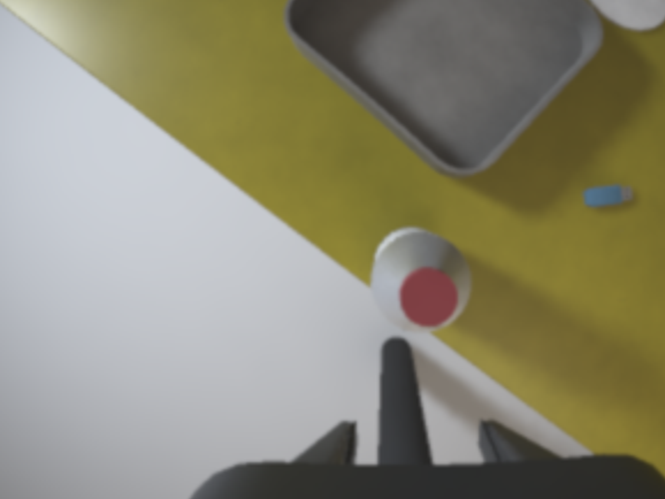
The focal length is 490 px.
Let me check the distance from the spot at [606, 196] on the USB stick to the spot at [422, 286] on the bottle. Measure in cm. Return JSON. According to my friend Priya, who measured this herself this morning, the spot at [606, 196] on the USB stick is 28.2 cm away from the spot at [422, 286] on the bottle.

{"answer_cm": 28.2}

